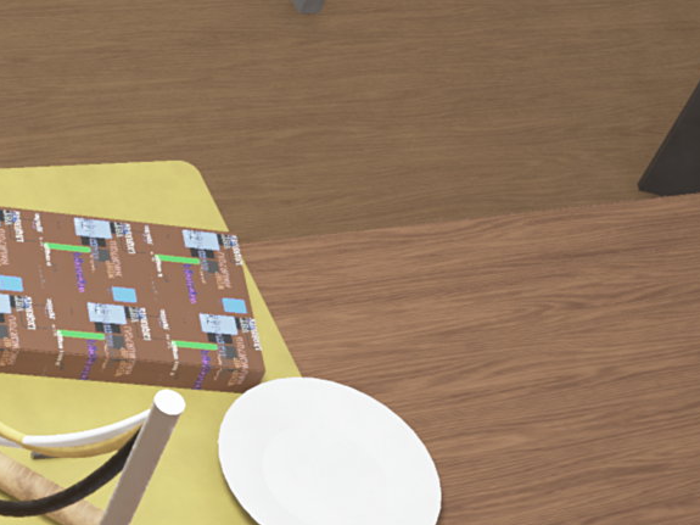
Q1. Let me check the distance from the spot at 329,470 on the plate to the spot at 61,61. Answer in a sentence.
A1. The 3D distance between the spot at 329,470 on the plate and the spot at 61,61 comes to 1.34 m.

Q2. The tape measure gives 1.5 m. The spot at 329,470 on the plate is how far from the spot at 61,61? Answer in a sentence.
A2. As the crow flies, the spot at 329,470 on the plate to the spot at 61,61 is 1.5 m.

